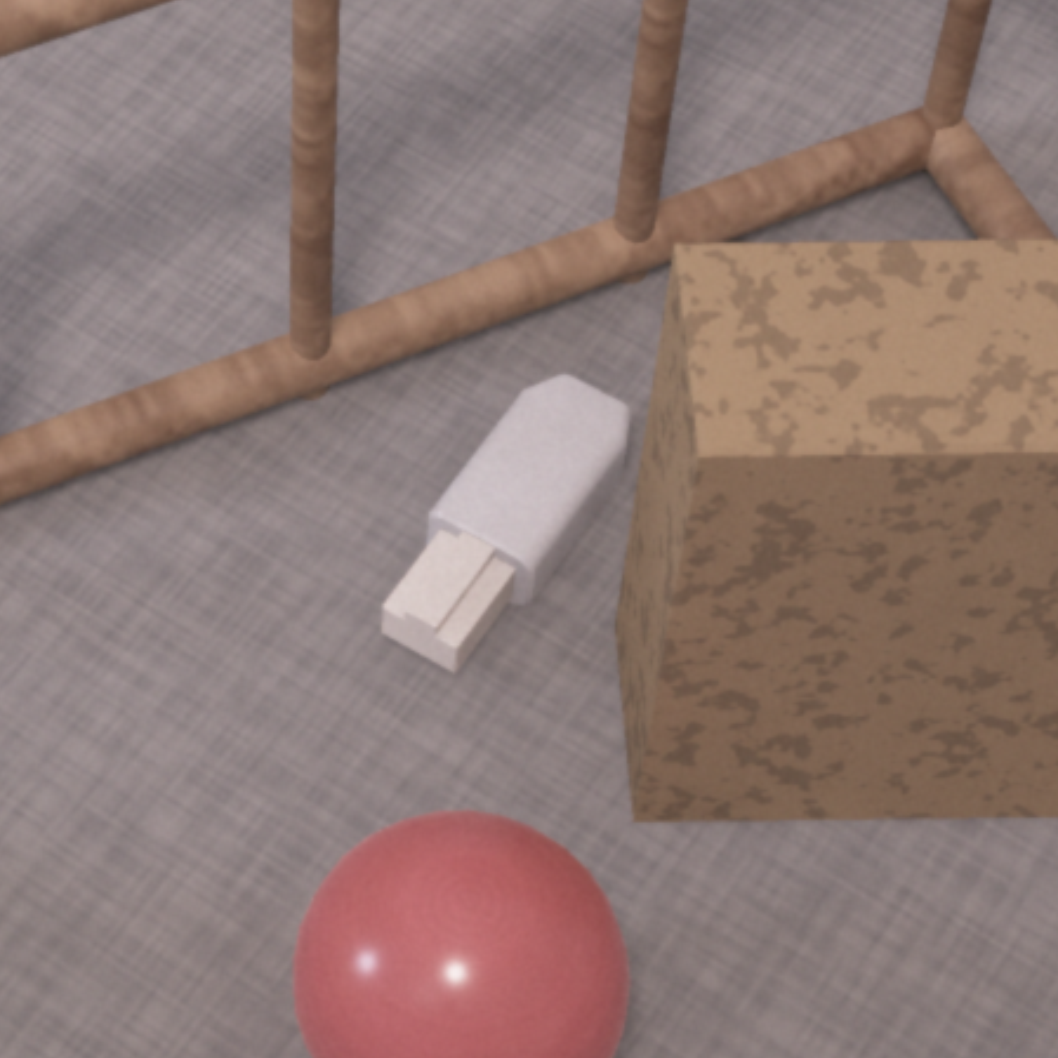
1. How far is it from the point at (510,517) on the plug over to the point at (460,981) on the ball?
approx. 8.5 cm
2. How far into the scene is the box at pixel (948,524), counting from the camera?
approx. 37.4 cm
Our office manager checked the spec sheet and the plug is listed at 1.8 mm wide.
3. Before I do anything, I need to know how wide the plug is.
1.8 mm can't be right. It looks like about 1.8 cm.
